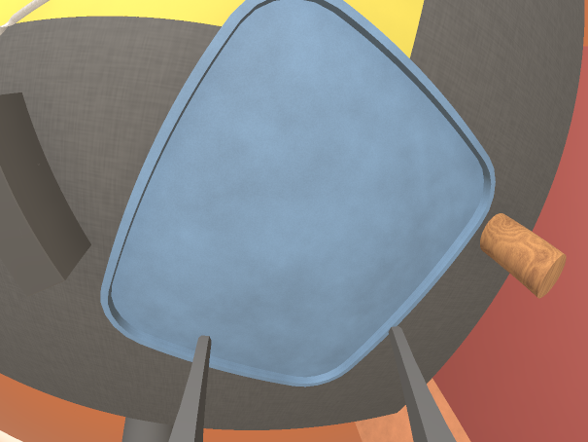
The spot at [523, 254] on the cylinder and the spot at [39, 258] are 34 centimetres apart.
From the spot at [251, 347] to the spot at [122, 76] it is 22 centimetres.
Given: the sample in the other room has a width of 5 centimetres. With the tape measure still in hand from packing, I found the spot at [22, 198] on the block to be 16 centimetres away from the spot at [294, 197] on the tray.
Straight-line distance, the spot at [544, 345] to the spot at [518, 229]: 29 centimetres.
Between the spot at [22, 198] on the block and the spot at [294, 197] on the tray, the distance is 16 centimetres.
